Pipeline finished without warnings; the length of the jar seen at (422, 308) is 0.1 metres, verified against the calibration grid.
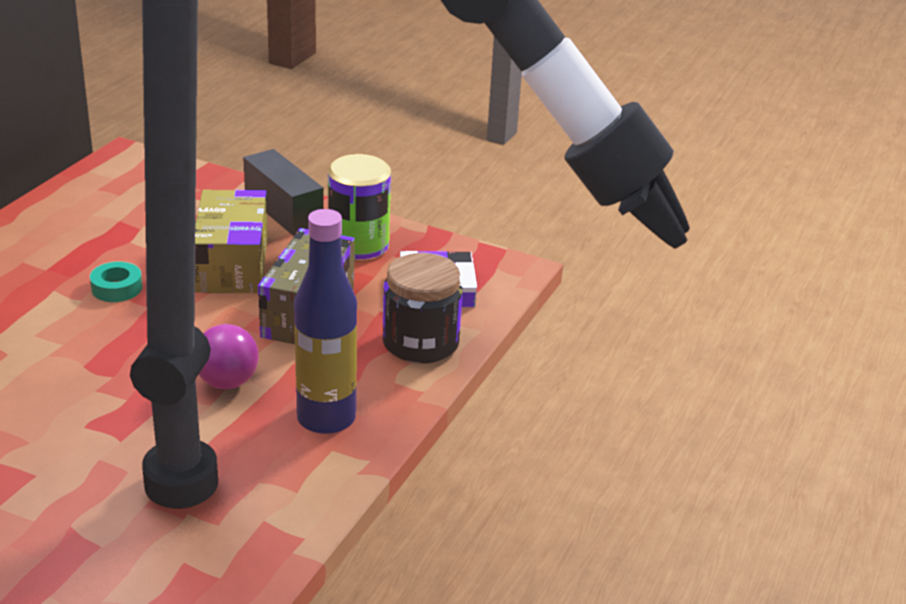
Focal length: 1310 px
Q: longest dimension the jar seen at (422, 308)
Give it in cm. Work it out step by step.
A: True size ~ 10.0 cm, as given
There's nothing to calculate: the length is 10.0 cm.
